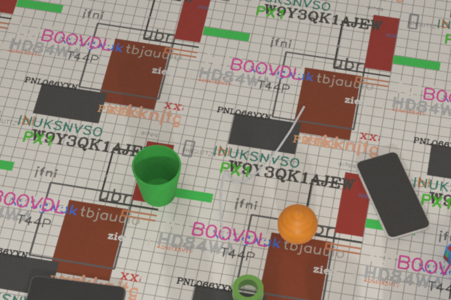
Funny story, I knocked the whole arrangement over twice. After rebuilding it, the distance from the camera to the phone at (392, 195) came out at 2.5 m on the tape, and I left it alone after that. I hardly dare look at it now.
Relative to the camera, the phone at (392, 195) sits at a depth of 2.5 m.
